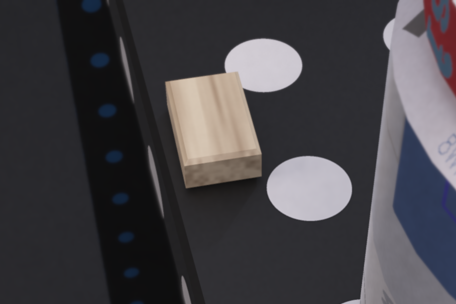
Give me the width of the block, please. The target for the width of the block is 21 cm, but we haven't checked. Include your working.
Distance ≈ 28.7 cm
Opposite edges: (175, 137), (251, 120)
Span in pixels = √((251 − 175)² + (137 − 120)²) = 78 px
Focal length ≈ 1120 px
True span = distance × span in pixels ÷ focal length = 28.7 × 78 ÷ 1120 = 2.0 cm
